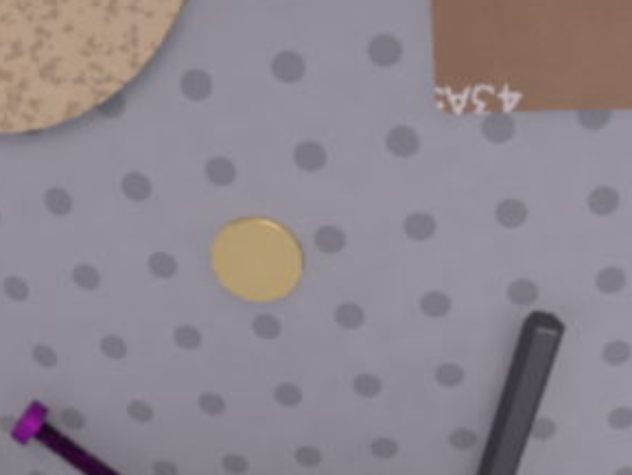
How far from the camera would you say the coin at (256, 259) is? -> About 7.9 inches
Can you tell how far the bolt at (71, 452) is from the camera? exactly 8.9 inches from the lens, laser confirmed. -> 8.9 inches
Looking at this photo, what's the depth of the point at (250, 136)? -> About 7.4 inches
